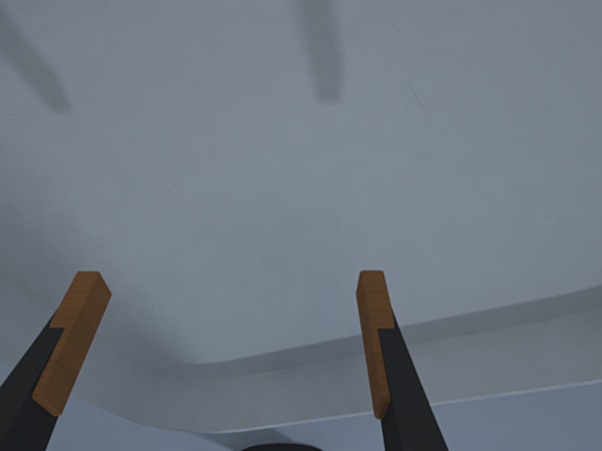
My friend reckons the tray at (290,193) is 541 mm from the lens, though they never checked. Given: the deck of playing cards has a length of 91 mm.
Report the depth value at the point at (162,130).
110 mm
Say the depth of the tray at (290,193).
130 mm
